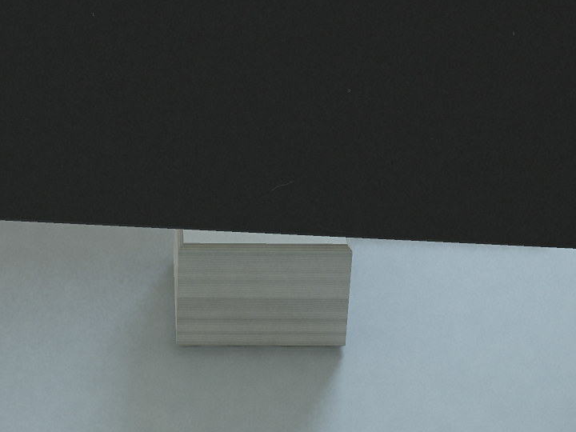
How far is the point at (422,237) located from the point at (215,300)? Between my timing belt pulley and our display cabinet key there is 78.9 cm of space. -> around 13.1 cm
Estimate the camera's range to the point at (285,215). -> around 29 cm
